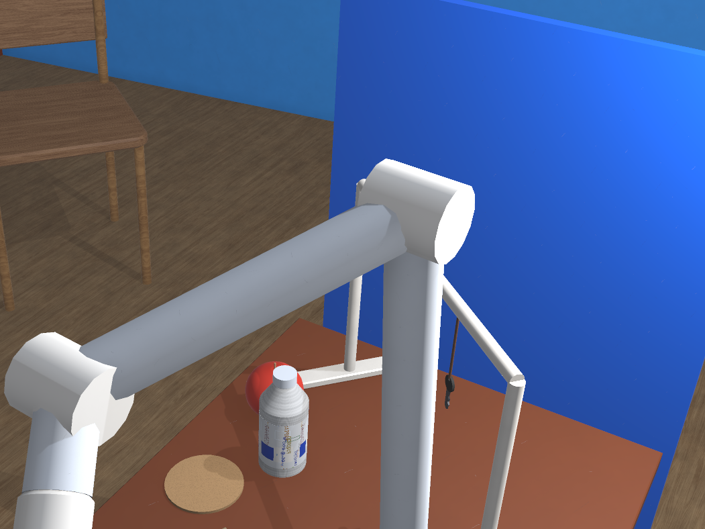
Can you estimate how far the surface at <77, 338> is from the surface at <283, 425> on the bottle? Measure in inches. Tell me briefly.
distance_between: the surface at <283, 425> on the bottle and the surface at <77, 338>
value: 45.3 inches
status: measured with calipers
From what you told me, 45.3 inches.
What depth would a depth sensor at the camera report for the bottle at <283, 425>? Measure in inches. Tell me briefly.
37.2 inches.
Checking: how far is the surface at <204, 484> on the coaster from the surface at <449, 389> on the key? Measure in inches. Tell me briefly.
10.7 inches
